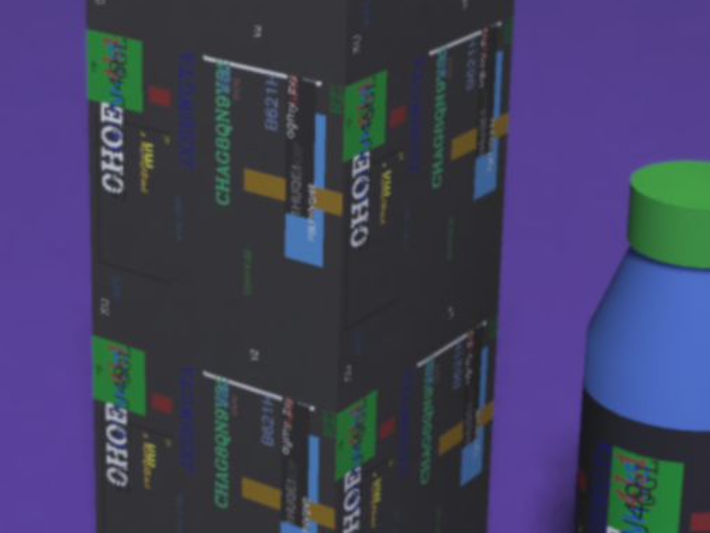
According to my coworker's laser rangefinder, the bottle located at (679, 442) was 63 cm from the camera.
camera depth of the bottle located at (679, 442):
63 cm
